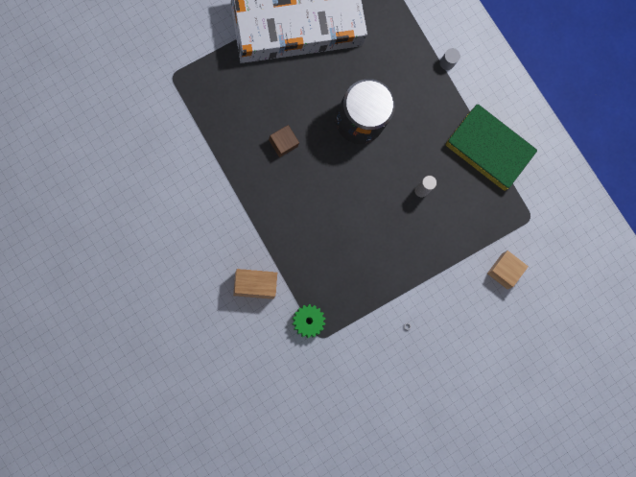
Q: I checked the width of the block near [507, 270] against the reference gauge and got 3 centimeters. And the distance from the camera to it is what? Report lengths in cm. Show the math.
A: True size = 3.0 cm (as stated)
Edge pixels: (496, 261), (519, 279)
Size in the image = √((519 - 496)² + (279 - 261)²) = 29 px
Focal length ≈ 1470 px
Depth = focal length × true size / size in the image = 1470 × 3.0 / 29 = 152.1 cm
